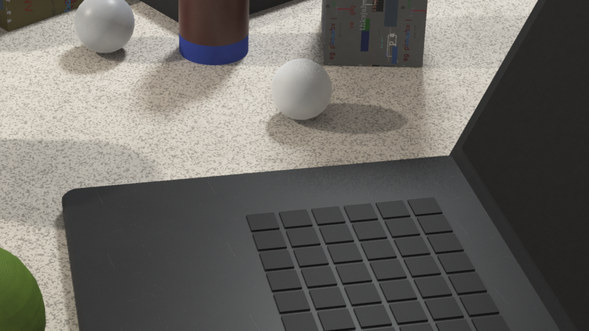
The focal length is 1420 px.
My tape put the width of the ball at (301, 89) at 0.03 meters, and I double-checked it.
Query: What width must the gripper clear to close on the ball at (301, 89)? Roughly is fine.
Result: 0.03 meters
